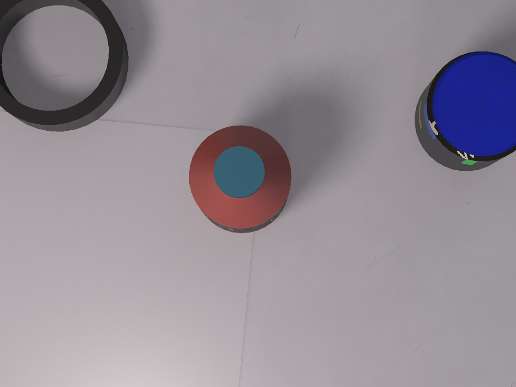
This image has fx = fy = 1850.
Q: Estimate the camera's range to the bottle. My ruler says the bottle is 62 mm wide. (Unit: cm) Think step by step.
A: True span ≈ 6.2 cm (as stated)
Edges: (198, 207), (284, 150)
Apparent span = √((284 - 198)² + (207 - 150)²) = 103 px
Distance from the camera = focal length · true span / apparent span = 1850 · 6.2 / 103 = 111.4 cm
